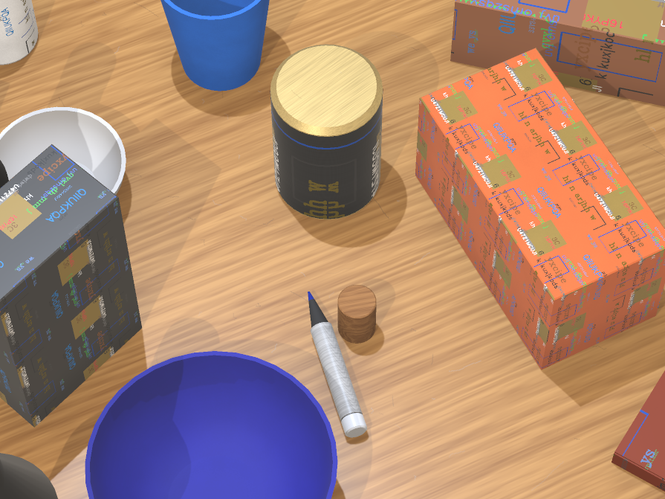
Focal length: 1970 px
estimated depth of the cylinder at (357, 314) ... 1291 millimeters
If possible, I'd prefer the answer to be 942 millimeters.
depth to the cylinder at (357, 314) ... 1291 millimeters
